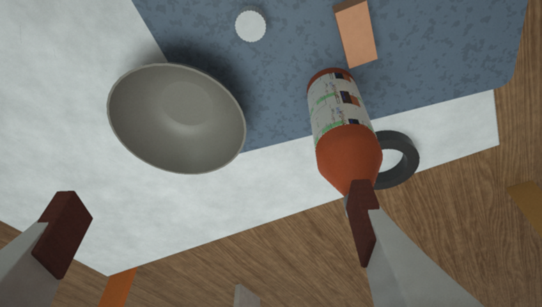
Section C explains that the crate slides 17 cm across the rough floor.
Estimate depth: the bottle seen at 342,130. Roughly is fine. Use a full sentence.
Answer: The camera sees the bottle seen at 342,130 at a depth of 31 cm.
